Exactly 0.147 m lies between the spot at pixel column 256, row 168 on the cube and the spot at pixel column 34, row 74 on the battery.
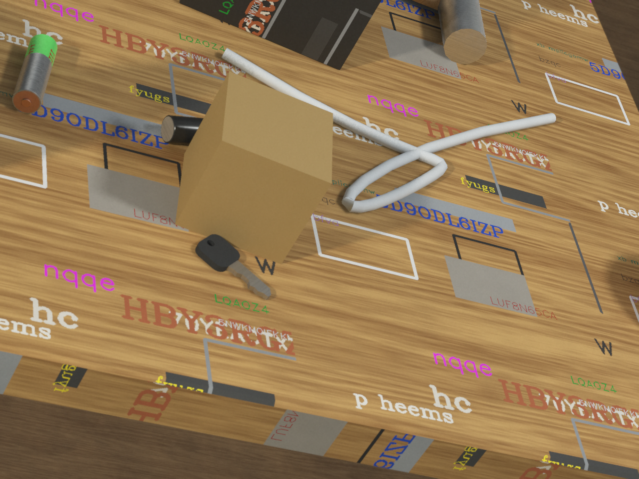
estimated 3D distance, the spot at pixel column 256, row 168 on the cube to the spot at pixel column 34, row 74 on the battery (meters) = 0.147
